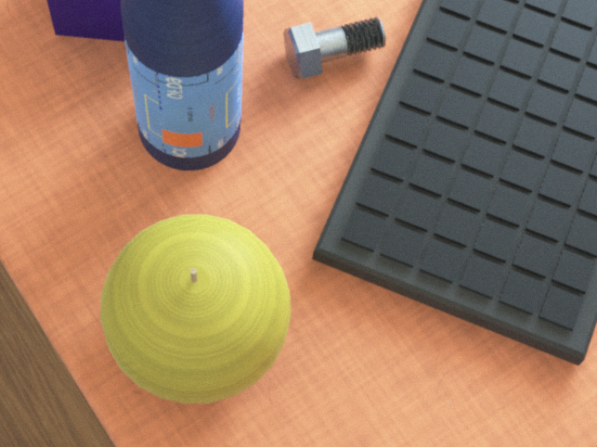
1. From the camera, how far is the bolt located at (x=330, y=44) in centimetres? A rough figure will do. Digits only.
59
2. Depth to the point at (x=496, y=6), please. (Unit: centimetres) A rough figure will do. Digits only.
61
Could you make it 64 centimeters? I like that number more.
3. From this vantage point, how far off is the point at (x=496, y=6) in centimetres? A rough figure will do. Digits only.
61
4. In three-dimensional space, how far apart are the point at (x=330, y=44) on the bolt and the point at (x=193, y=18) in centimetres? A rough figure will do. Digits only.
13
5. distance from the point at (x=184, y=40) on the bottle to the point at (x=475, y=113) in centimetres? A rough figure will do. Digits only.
17
